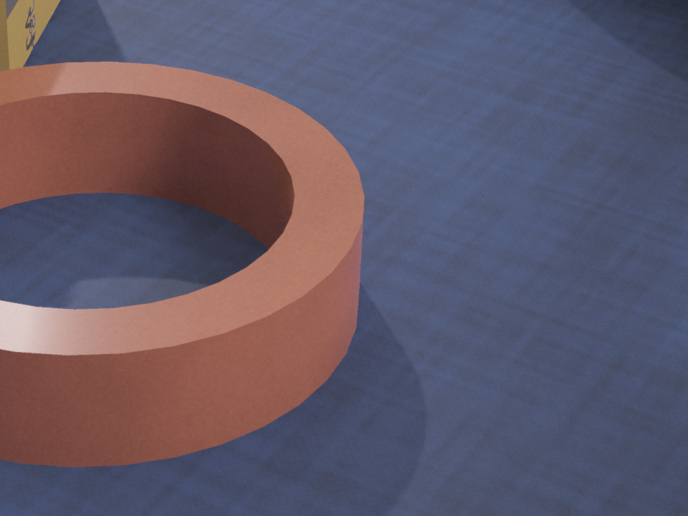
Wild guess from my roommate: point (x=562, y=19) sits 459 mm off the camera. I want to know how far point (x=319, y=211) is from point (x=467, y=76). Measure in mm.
107

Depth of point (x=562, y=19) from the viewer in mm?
486

